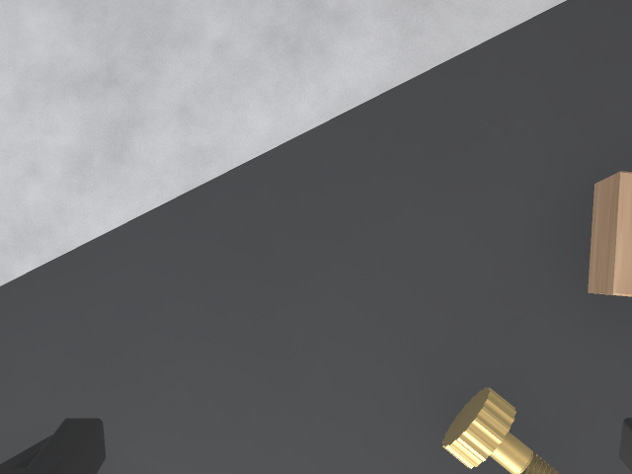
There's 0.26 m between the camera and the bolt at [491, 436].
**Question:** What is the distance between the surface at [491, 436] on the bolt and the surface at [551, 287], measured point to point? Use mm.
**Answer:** 78 mm

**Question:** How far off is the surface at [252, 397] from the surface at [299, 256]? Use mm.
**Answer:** 75 mm

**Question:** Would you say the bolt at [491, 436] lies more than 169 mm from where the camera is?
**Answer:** yes

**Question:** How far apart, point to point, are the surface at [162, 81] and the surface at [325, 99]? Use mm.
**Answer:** 90 mm

